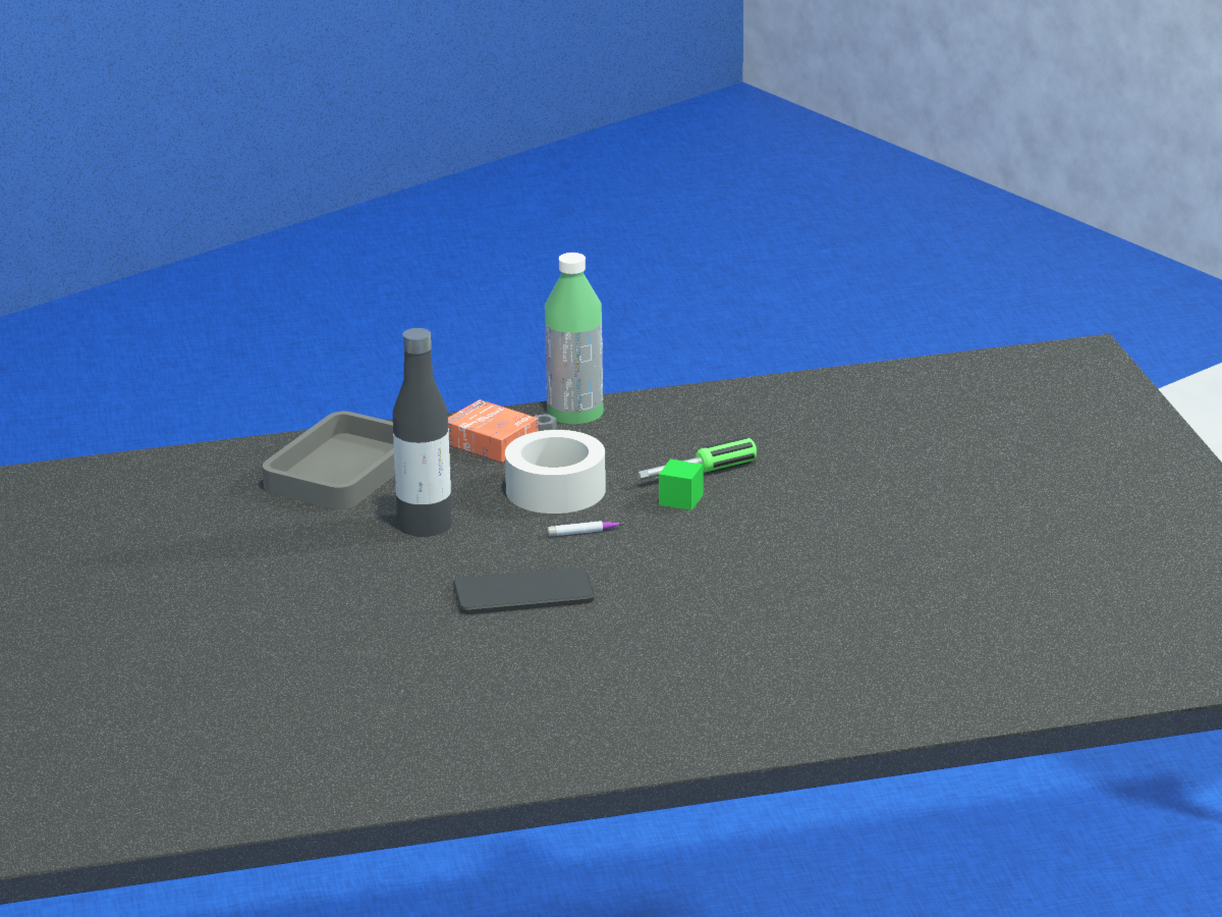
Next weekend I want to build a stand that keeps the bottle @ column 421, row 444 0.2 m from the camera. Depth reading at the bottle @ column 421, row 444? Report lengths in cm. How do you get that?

Actual size ≈ 23.7 cm
Endpoints: (416, 328), (425, 536)
Size in the image = √((425 - 416)² + (536 - 328)²) = 208 px
Focal length ≈ 3690 px
Distance = focal length × actual size / size in the image = 3690 × 23.7 / 208 = 420.4 cm
